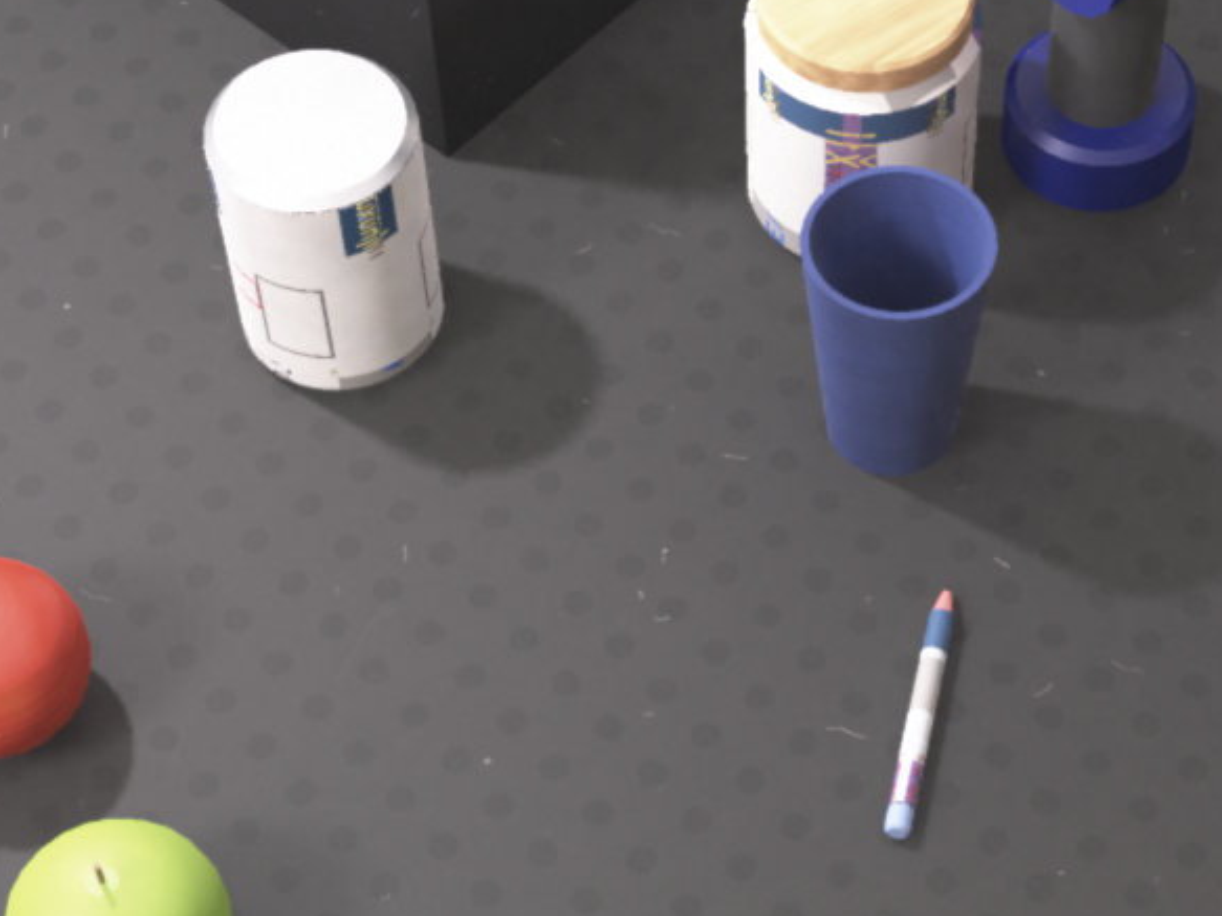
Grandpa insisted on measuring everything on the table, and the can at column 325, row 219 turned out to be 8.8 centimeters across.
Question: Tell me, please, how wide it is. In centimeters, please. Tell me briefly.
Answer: 8.8 centimeters wide.

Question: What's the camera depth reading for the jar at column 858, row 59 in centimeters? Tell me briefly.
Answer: 145.7 centimeters from the camera.

